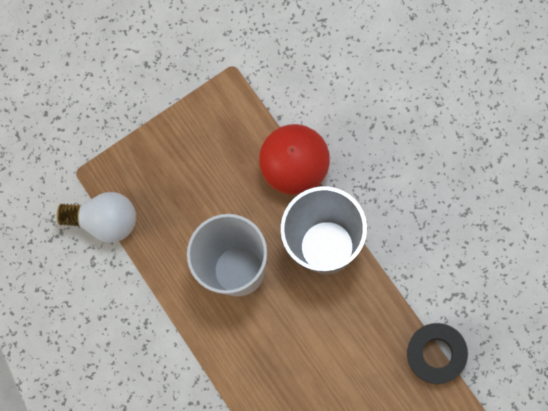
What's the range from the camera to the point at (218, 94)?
1244 millimetres.
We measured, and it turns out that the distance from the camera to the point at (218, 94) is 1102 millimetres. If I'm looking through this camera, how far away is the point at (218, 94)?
1102 millimetres.
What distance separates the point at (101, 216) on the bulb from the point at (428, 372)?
352 millimetres.
